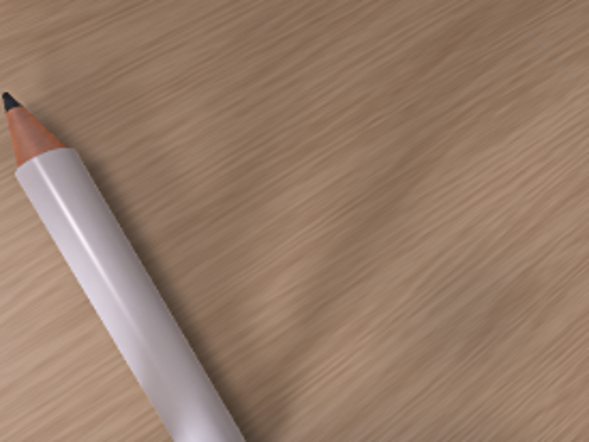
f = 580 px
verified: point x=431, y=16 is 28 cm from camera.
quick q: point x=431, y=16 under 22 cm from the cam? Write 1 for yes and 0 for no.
0
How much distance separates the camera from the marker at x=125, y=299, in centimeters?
20.8 cm
